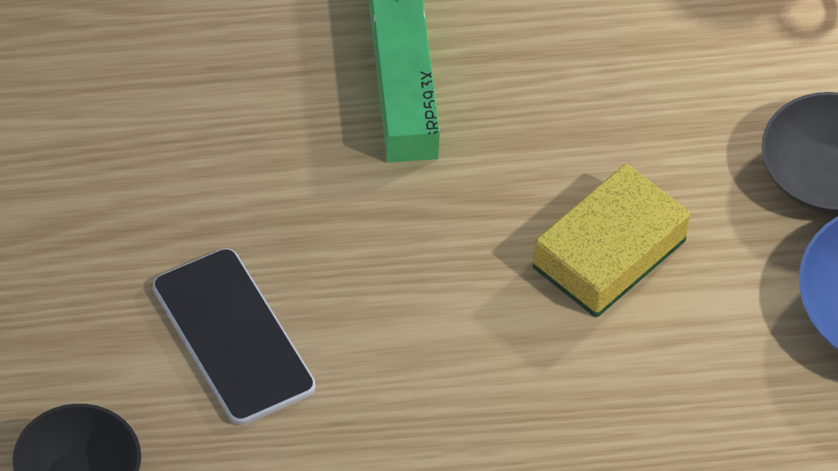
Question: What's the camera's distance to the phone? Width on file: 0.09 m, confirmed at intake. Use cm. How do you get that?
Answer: Real size = 9.0 cm (from the question)
Edges: (193, 359), (272, 312)
Size in pixels = √((272 − 193)² + (359 − 312)²) = 92 px
Focal length ≈ 3350 px
Depth = focal length × real size ÷ size in pixels = 3350 × 9.0 ÷ 92 = 327.7 cm
